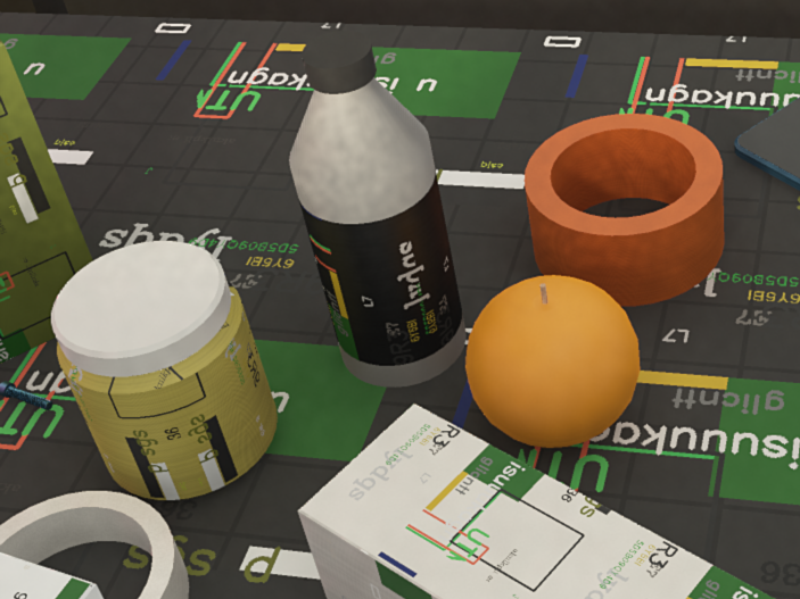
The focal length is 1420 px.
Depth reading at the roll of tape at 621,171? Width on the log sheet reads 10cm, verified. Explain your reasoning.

Physical size ≈ 10.0 cm (as stated)
Opposite edges: (529, 213), (722, 206)
Size in the image = sqrt((722 - 529)^2 + (213 - 206)^2) = 193 px
Distance = focal length * physical size / size in the image = 1420 * 10.0 / 193 = 73.6 cm
